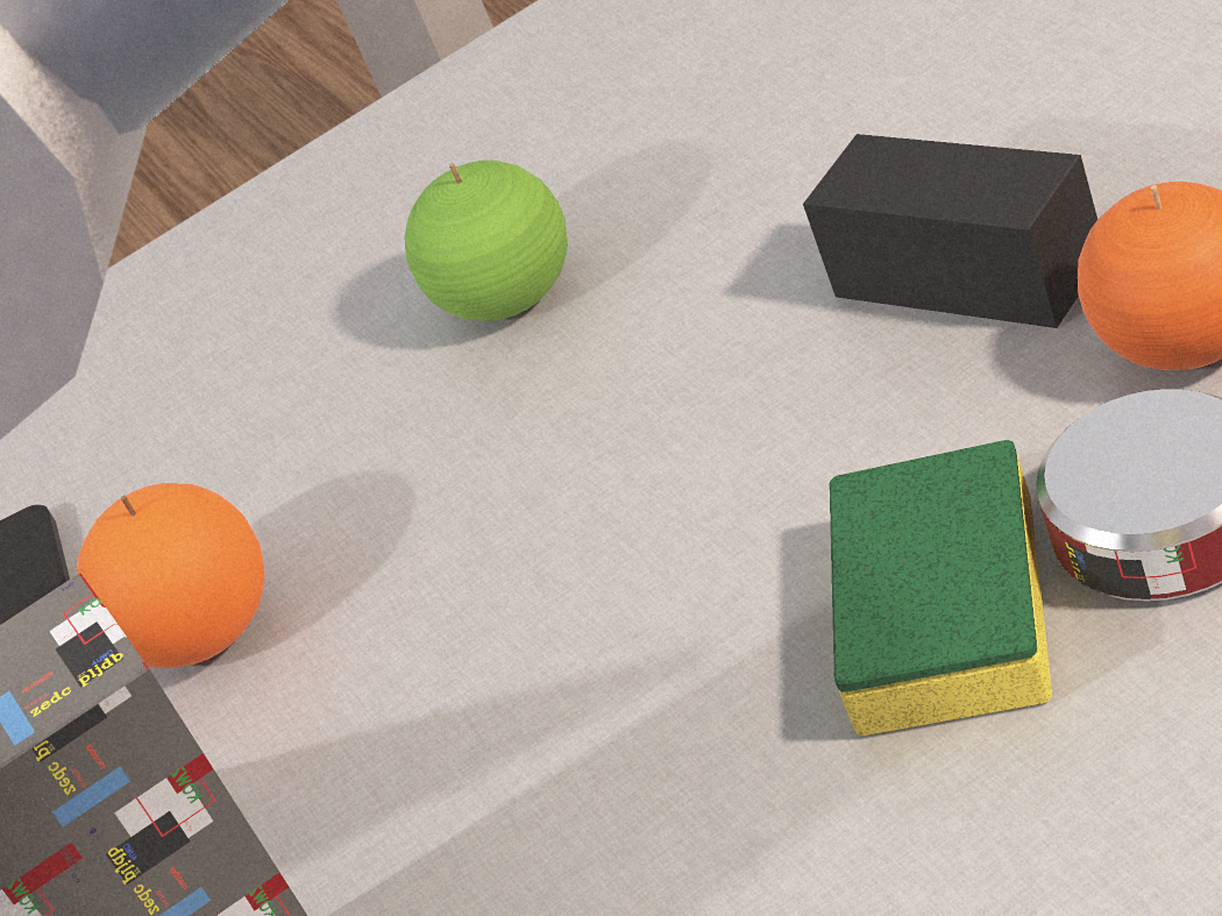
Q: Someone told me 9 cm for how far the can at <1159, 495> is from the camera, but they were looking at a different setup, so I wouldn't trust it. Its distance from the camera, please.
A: About 93.6 cm
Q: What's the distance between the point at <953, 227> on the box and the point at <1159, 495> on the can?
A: About 17.9 cm
